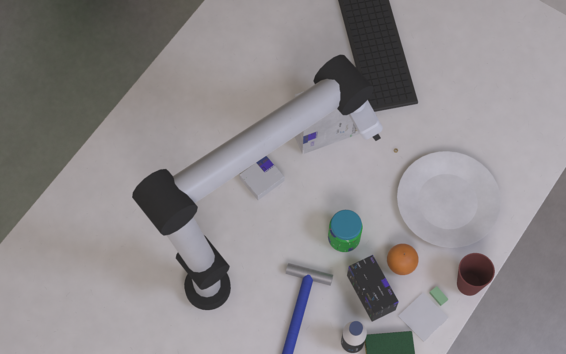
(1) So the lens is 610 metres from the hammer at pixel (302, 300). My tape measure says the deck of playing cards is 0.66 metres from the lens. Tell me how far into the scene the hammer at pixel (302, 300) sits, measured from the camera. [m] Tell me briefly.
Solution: 610 metres can't be right. It looks like about 2.51 metres.
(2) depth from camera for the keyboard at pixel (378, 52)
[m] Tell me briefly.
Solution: The camera is 2.78 metres from the keyboard at pixel (378, 52).
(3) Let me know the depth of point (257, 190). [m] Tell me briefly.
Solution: Close to 2.61 metres.
